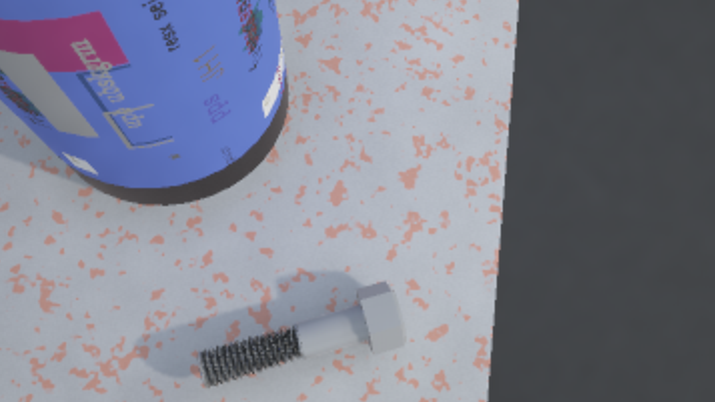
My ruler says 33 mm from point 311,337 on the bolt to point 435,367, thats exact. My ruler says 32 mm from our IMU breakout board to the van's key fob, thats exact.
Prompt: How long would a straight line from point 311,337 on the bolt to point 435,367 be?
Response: 33 mm

